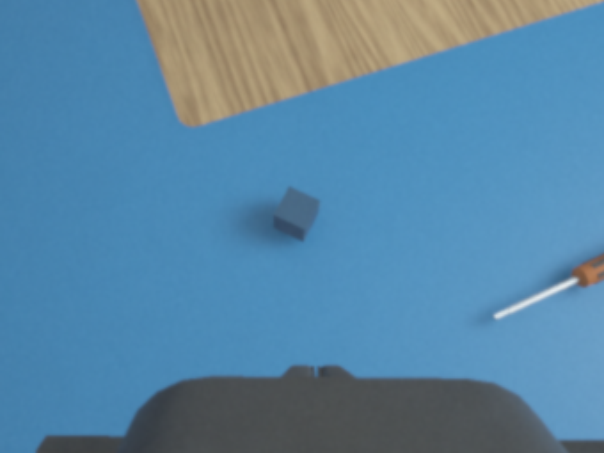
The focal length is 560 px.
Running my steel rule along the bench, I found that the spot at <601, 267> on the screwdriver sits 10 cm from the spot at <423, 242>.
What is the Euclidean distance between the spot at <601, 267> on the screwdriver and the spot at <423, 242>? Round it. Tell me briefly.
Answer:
10 cm
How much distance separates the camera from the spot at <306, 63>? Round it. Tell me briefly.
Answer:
It's 39 cm away.
